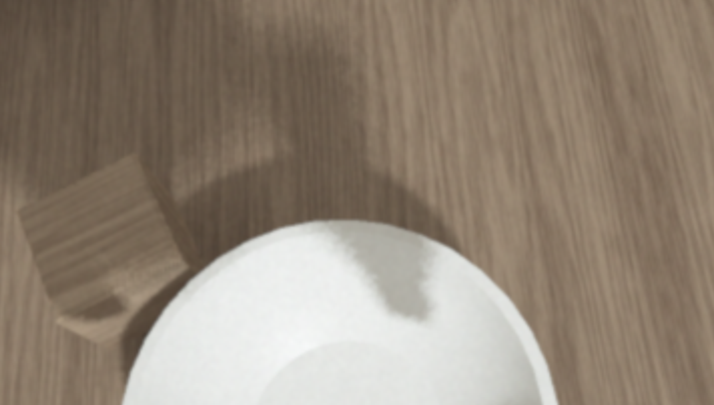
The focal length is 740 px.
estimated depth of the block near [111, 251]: 18.3 centimetres
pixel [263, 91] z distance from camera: 23.8 centimetres
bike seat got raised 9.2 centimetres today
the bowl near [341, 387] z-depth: 19.4 centimetres
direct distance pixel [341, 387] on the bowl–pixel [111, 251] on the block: 6.9 centimetres
